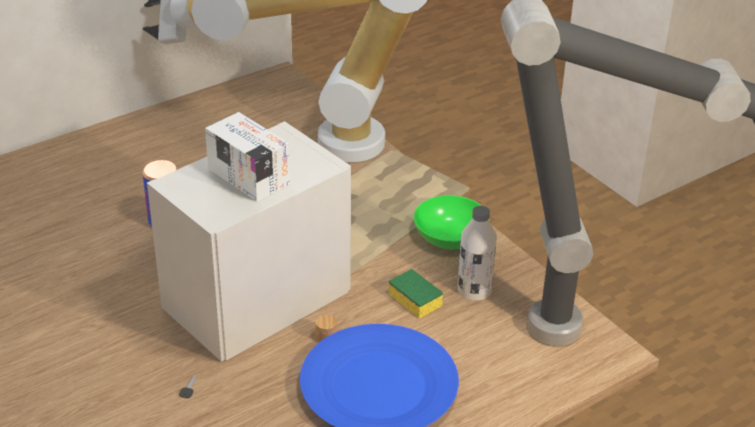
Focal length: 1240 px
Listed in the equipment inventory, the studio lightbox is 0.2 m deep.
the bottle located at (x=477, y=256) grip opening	0.06 m
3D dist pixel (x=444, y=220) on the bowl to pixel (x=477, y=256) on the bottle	0.24 m
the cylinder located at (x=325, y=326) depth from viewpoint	2.1 m
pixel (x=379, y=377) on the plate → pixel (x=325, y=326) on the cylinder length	0.13 m
